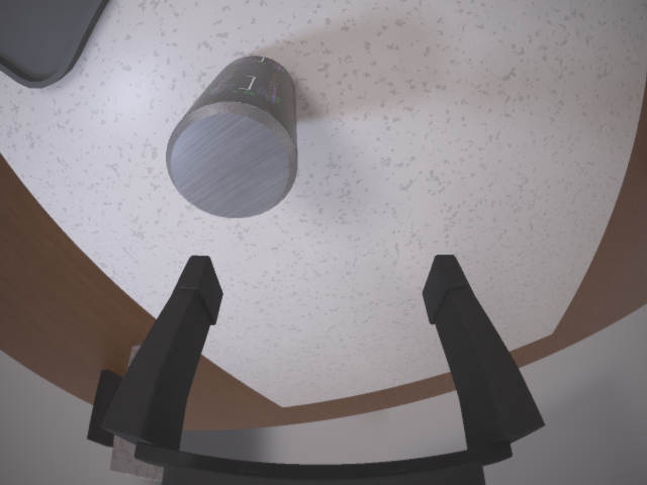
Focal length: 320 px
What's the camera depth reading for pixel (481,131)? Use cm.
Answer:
Approximately 26.6 cm.
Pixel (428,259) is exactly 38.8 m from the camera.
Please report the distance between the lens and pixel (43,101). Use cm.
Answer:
Pixel (43,101) sits about 19.2 cm away.
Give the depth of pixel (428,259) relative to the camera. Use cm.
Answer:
It looks closer to 38.8 cm, so I'd double-check that 38.8 m.
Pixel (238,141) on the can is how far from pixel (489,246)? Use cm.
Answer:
approx 36.4 cm
